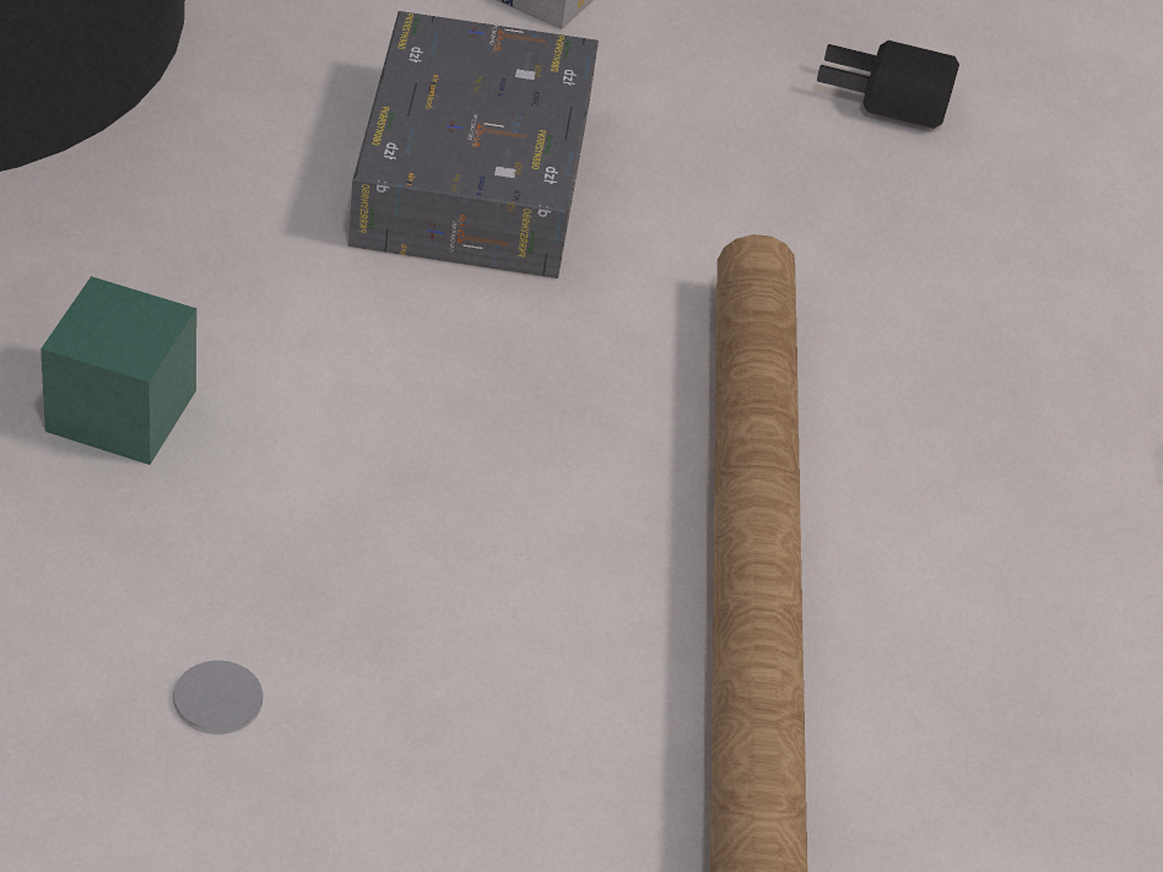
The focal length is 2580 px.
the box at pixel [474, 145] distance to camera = 83cm
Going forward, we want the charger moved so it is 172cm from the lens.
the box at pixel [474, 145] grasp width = 7cm
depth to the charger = 88cm
